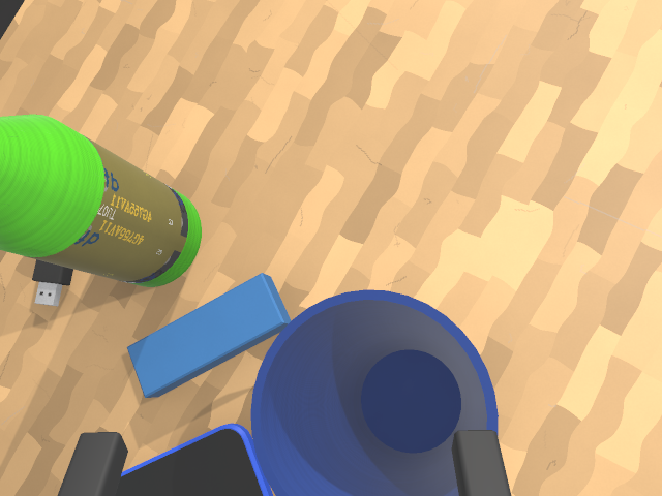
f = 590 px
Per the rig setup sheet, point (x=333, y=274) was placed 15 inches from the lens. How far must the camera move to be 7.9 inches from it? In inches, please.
7.1 inches
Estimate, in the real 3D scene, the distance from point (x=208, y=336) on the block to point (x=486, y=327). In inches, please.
6.7 inches
